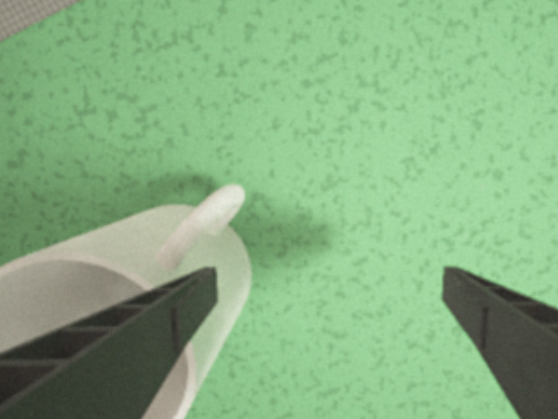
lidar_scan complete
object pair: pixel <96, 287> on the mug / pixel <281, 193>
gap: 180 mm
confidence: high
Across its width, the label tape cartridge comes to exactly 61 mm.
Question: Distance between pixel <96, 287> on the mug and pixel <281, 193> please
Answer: 180 mm.

